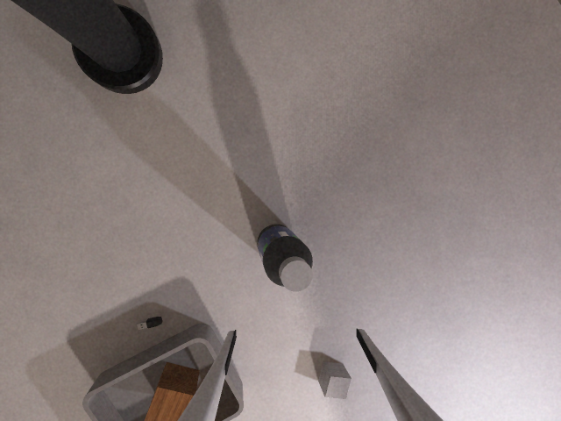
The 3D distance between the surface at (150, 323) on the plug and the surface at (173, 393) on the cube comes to 8.8 centimeters.
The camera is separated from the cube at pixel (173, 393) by 33.9 centimeters.
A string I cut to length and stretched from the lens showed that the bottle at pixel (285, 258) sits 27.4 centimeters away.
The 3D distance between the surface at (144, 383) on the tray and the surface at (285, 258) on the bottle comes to 28.5 centimeters.
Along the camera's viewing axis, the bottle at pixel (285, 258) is 27.4 centimeters out.
